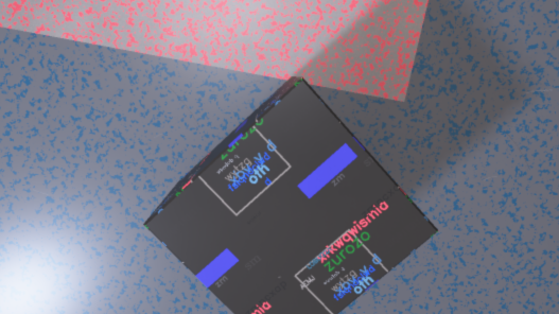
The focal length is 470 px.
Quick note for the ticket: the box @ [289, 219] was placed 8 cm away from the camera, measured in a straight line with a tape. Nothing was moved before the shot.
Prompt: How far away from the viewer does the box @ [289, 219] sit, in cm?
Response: 8

